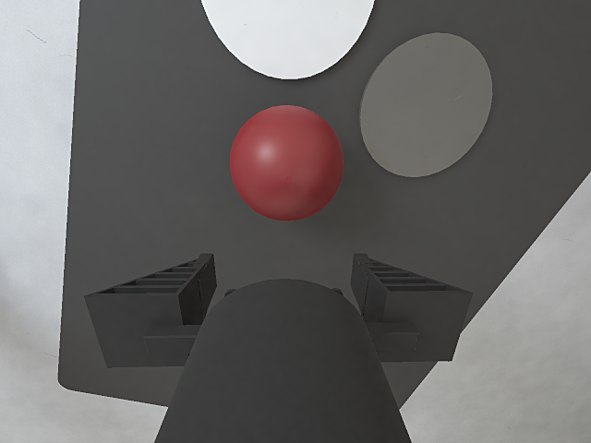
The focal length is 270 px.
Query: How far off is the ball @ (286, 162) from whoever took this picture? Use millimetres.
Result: 127 mm
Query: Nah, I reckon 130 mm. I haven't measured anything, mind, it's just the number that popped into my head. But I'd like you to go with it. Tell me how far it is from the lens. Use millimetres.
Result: 127 mm
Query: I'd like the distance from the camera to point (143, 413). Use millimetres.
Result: 295 mm
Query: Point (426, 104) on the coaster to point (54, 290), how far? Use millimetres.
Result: 326 mm
